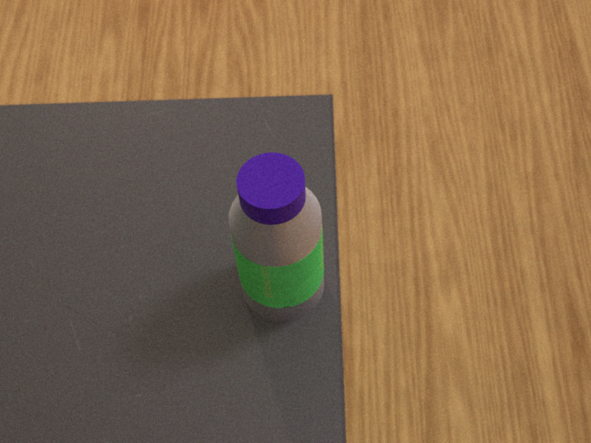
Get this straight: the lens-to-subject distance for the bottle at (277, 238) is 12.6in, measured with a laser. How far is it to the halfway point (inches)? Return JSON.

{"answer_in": 6.3}

